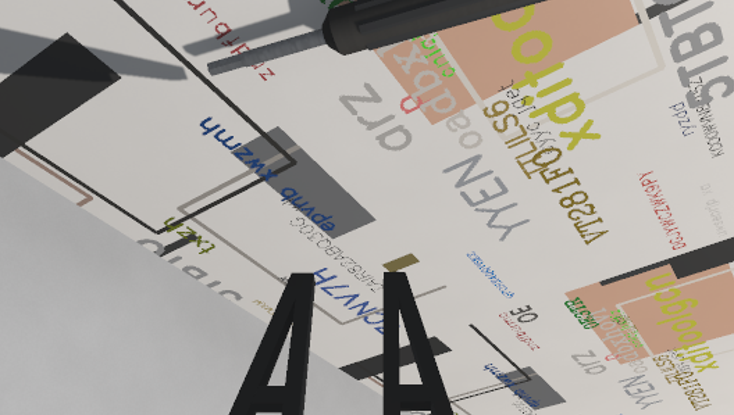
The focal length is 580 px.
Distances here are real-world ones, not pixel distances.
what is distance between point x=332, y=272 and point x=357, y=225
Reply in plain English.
Just about 32 millimeters.
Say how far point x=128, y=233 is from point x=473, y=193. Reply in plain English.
That's roughly 126 millimeters.
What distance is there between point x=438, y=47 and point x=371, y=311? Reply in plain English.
About 137 millimeters, straight-line.
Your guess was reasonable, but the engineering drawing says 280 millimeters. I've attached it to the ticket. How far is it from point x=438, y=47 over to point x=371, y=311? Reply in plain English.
It's 280 millimeters, as stated.
